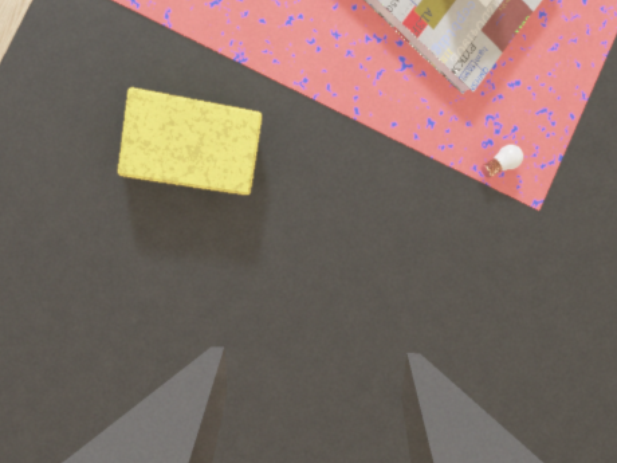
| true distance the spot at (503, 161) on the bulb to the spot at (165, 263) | 0.271 m |
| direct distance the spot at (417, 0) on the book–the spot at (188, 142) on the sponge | 0.196 m |
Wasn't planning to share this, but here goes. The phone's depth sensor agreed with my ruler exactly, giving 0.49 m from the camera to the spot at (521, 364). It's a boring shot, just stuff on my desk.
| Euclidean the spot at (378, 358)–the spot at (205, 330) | 0.141 m |
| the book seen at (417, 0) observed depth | 0.411 m |
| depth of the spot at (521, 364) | 0.49 m |
